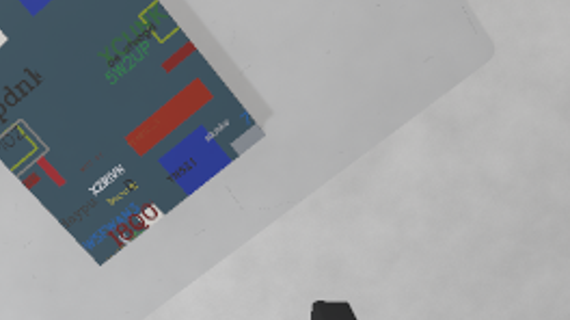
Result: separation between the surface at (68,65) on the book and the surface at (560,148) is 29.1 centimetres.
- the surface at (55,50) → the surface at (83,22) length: 2.2 centimetres.
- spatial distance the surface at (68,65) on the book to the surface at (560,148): 29.1 centimetres.
